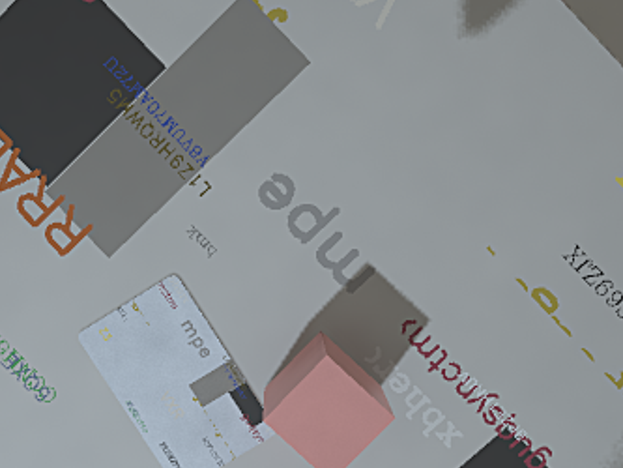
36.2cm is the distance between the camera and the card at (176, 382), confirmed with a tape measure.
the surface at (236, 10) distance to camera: 34.1cm
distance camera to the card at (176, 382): 36.2cm
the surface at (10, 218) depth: 34.8cm
